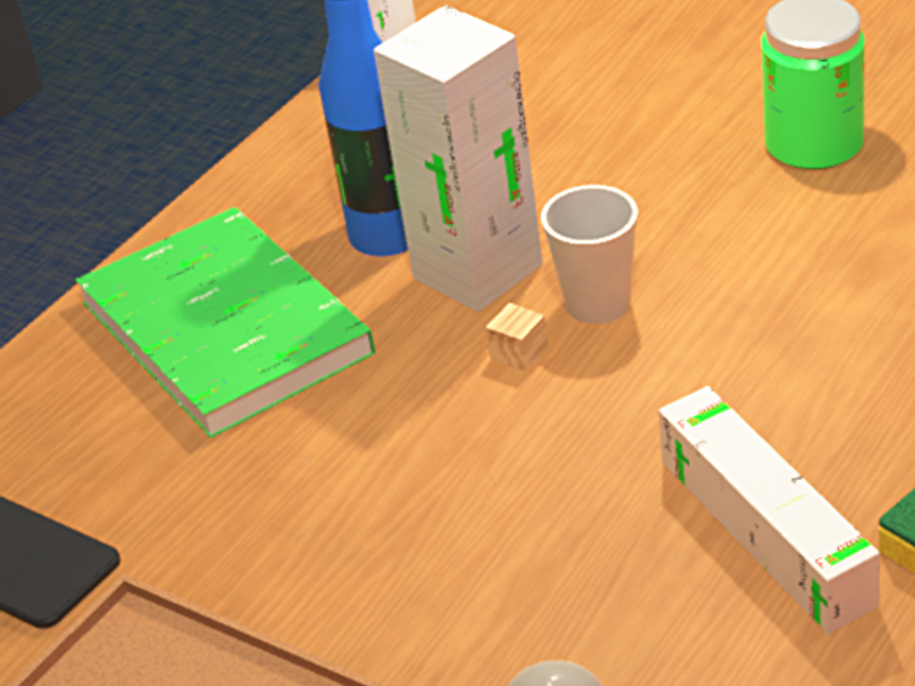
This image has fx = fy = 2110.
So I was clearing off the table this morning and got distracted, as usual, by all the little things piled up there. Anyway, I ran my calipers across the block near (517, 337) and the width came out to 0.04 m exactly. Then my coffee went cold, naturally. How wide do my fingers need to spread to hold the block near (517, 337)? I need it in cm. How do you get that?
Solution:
Physical size = 4.0 cm (given)
There's nothing to calculate: the width is 4.0 cm.
